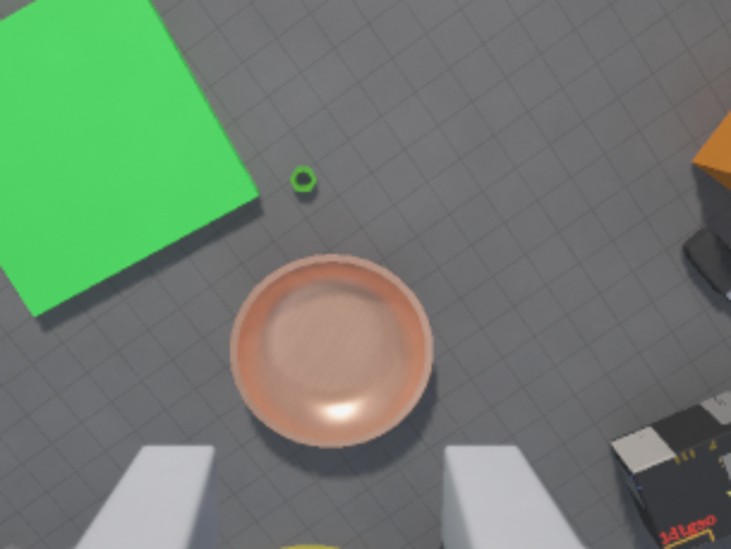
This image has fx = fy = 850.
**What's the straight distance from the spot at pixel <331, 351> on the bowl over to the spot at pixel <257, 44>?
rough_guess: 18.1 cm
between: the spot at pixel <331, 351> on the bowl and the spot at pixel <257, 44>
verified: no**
roughly 13.3 cm

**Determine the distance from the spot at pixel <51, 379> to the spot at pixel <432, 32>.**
roughly 22 cm

